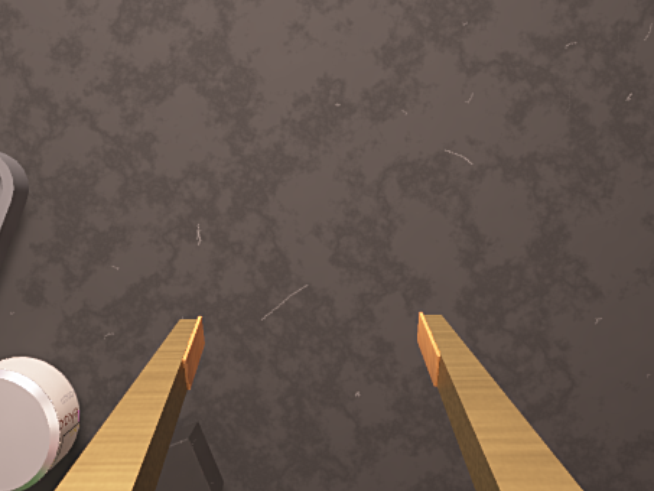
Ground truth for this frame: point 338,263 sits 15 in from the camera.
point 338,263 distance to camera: 15 in
